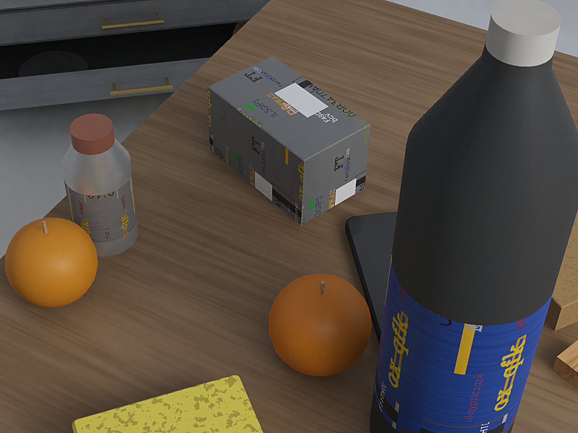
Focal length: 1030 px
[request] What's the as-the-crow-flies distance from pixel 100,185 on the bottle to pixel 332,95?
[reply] 10.9 inches.
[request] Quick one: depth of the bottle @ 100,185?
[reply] 28.4 inches.
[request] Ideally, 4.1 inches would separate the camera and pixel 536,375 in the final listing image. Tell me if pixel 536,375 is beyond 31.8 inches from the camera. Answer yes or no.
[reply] No.
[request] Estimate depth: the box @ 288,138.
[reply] 30.3 inches.
